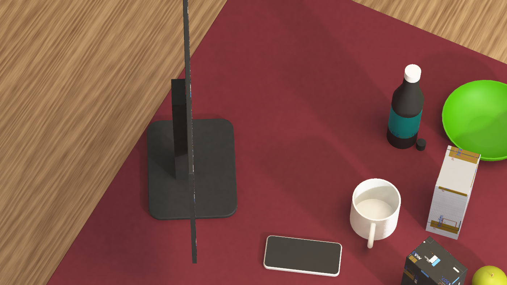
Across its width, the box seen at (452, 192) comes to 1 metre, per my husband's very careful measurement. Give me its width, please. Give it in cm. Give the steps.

1 metre can't be right, so I'll go by the picture.
Depth ≈ 295.3 cm
Opposite edges: (435, 187), (470, 197)
Apparent size = √((470 − 435)² + (197 − 187)²) = 36 px
Focal length ≈ 1630 px
Real size = depth × apparent size / focal length = 295.3 × 36 / 1630 = 6.5 cm
